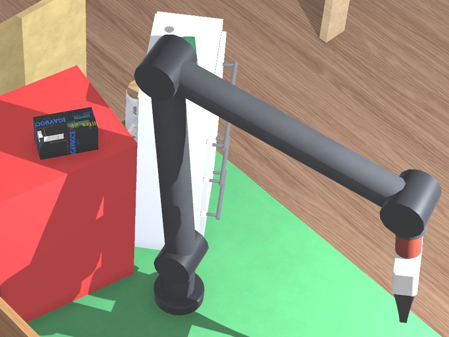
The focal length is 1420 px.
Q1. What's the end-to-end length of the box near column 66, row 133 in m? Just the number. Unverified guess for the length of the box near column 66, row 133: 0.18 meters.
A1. 0.14

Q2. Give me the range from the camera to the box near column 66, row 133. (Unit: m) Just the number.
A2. 3.09

